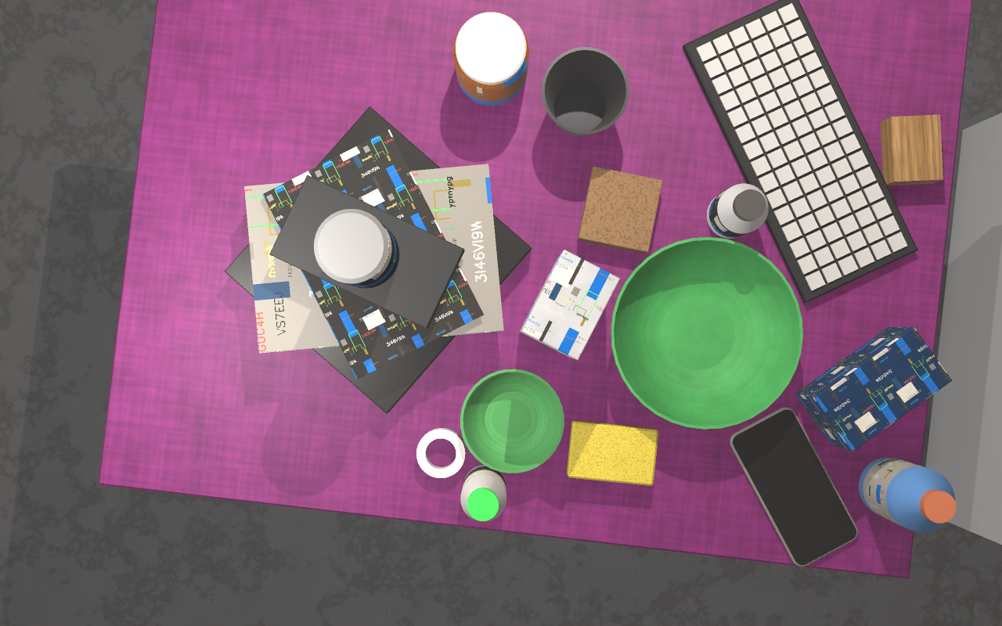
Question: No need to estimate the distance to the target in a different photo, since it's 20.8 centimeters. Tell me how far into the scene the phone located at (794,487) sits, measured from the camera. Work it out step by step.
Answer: Actual size ≈ 7.6 cm
Edge pixels: (761, 504), (825, 470)
Size in the image = √((825 - 761)² + (504 - 470)²) = 72 px
Focal length ≈ 1230 px
Distance from the camera = focal length · actual size / size in the image = 1230 · 7.6 / 72 = 129.8 cm
